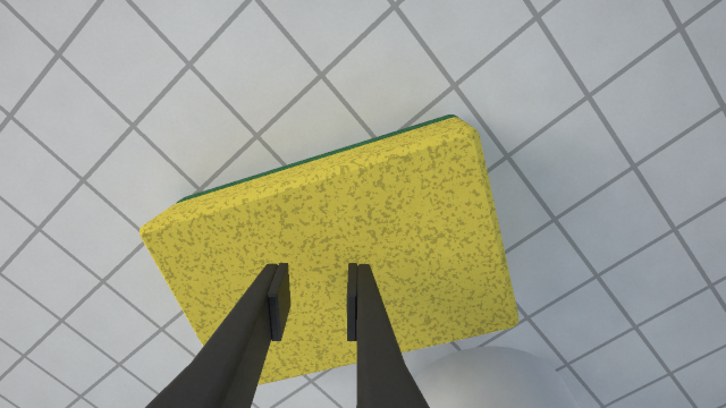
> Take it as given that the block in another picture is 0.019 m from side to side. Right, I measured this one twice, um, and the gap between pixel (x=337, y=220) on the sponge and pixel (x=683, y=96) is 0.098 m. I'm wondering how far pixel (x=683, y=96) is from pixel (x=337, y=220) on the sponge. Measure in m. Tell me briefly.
Measured in 3D, the distance from pixel (x=337, y=220) on the sponge to pixel (x=683, y=96) is 0.098 m.
